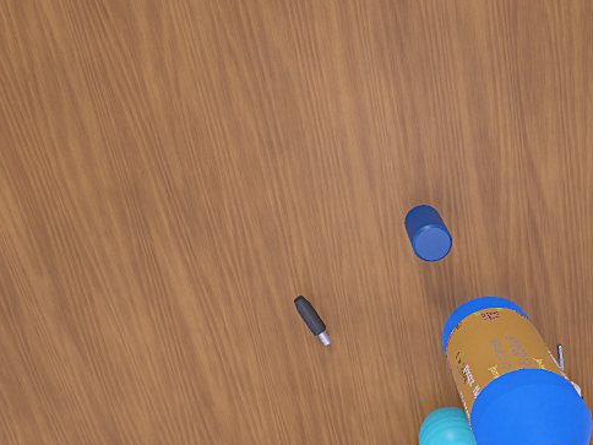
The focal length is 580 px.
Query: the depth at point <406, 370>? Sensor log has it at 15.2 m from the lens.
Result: 15.2 m can't be right. It looks like about 15.2 inches.
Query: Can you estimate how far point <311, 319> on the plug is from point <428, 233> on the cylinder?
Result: about 3.9 inches
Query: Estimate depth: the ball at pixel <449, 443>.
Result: about 14.1 inches
